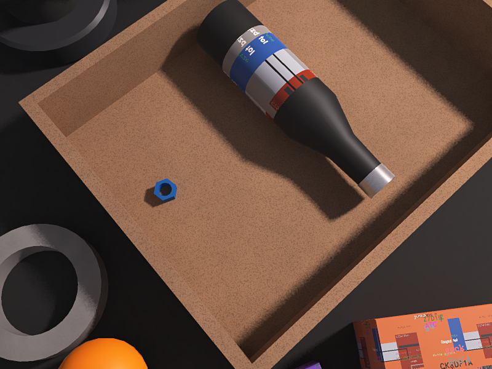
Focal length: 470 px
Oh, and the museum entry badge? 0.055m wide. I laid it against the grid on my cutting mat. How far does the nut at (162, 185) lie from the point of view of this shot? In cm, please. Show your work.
Physical size: about 2.1 cm
Edges: (155, 194), (176, 186)
Apparent size = sqrt((176 - 155)^2 + (194 - 186)^2) = 22 px
Distance = focal length * physical size / apparent size = 470 * 2.1 / 22 = 44.9 cm
